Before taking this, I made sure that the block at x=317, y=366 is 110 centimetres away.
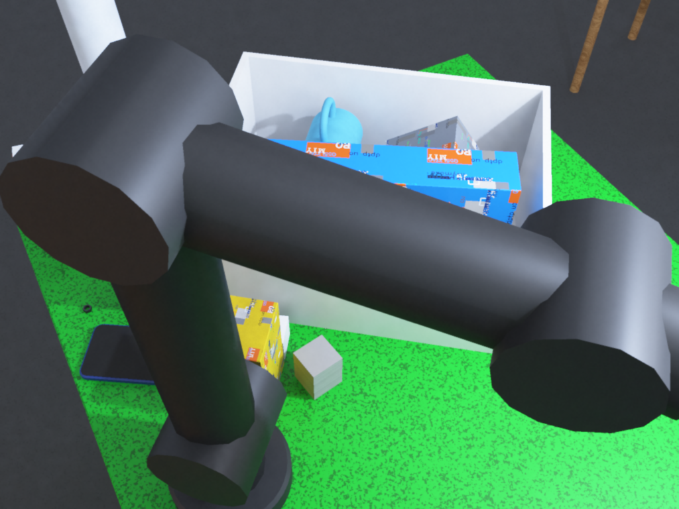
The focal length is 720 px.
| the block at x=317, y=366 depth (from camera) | 110 centimetres |
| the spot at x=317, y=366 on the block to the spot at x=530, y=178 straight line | 50.3 centimetres |
